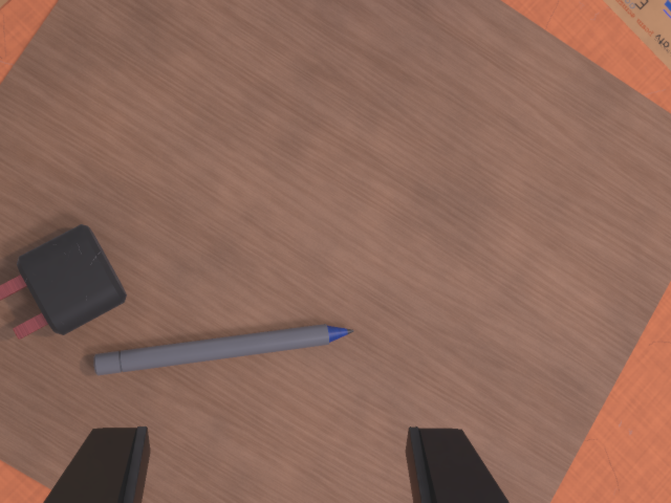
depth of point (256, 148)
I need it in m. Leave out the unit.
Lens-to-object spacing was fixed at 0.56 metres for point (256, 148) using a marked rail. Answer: 0.56
